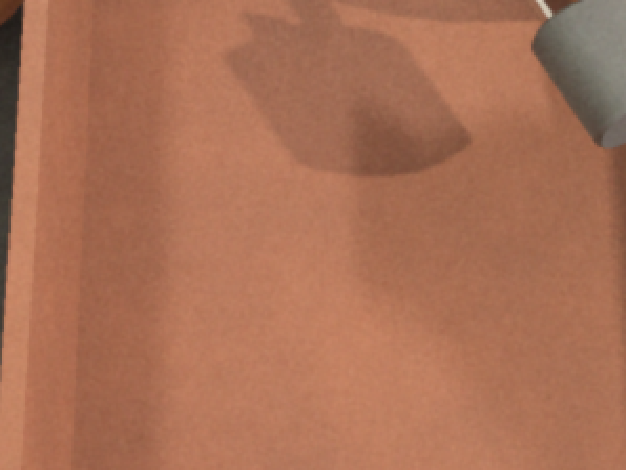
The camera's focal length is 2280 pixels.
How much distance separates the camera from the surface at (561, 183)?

61.9 centimeters

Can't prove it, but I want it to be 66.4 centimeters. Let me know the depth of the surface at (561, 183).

61.9 centimeters

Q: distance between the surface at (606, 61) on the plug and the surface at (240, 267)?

11.4 centimeters

